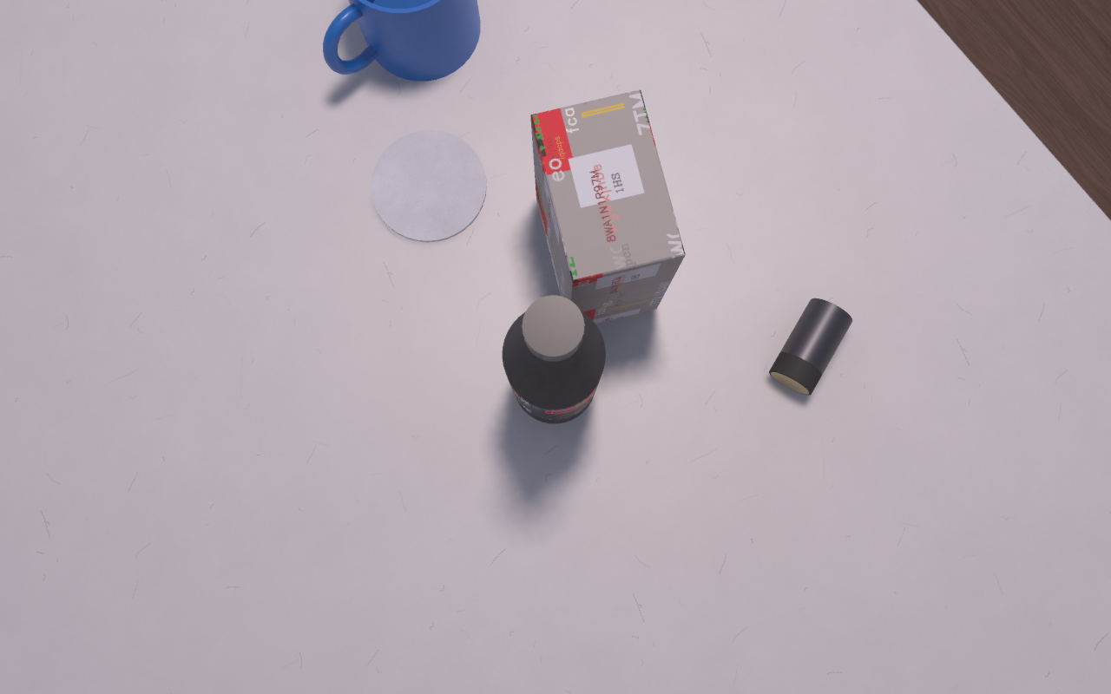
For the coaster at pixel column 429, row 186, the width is 8.5 cm.
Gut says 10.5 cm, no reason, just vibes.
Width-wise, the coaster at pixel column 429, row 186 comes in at 8.5 cm.
